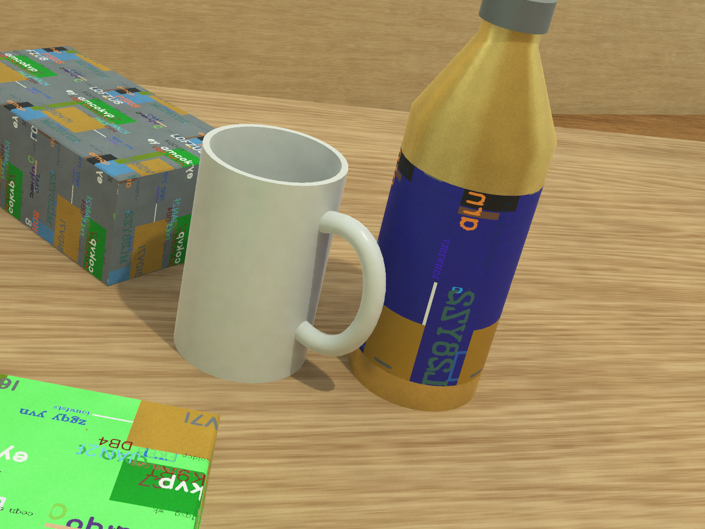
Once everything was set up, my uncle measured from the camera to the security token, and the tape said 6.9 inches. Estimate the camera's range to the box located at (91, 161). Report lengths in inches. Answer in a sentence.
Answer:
The z-distance from the camera to the box located at (91, 161) is 19.2 inches.
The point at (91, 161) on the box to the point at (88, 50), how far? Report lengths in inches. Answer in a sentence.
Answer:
A string stretched from the point at (91, 161) on the box to the point at (88, 50) would measure 95.6 inches.
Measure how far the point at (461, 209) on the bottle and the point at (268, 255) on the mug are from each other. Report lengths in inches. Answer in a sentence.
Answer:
Between the point at (461, 209) on the bottle and the point at (268, 255) on the mug, the distance is 3.4 inches.
